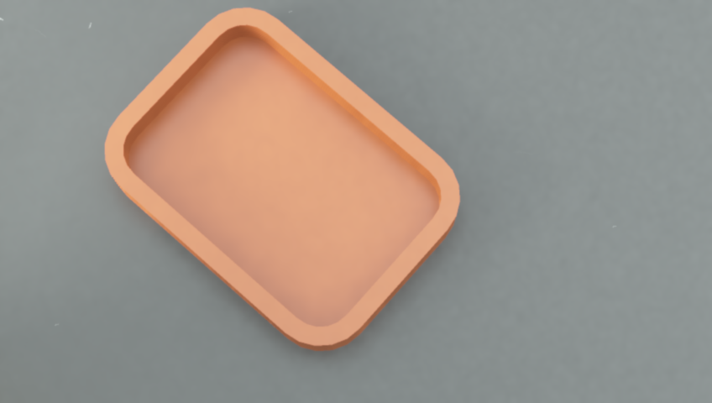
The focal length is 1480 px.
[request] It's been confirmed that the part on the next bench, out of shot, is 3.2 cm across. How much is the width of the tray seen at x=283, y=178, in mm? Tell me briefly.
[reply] Roughly 124 mm.
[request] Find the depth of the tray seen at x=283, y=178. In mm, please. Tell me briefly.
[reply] Estimated at 570 mm.
